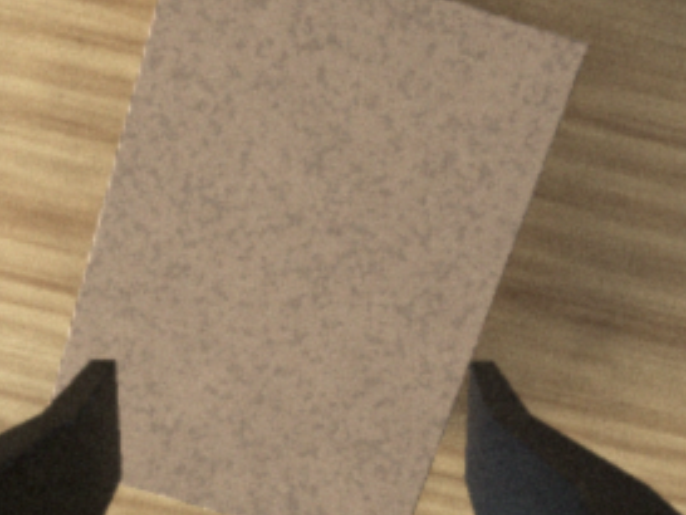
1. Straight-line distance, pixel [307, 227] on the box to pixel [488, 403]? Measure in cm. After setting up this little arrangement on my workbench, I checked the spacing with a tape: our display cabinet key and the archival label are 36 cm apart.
12
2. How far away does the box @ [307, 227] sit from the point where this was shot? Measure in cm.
25
